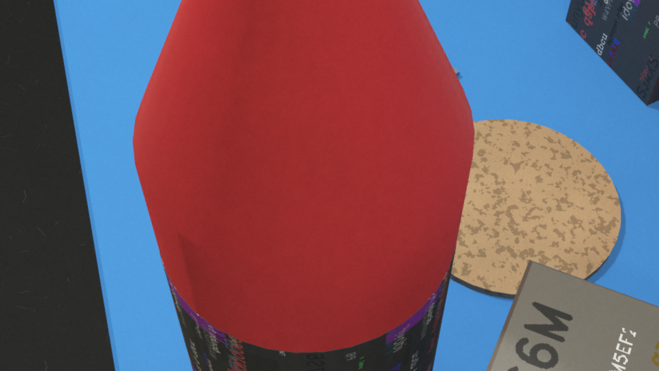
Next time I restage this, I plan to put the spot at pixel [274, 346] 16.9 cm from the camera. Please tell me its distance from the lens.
21.6 cm.

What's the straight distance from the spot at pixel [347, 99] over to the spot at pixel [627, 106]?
32.1 cm.

